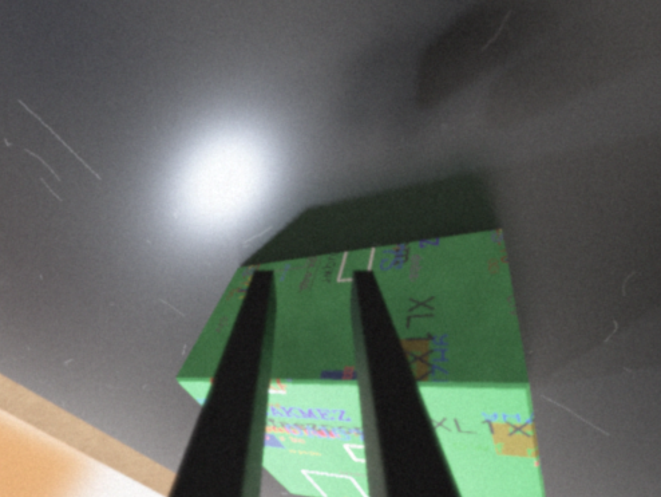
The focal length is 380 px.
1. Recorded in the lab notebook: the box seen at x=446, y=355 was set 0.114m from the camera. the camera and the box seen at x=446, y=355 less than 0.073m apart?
no
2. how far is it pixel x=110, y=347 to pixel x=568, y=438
0.321m
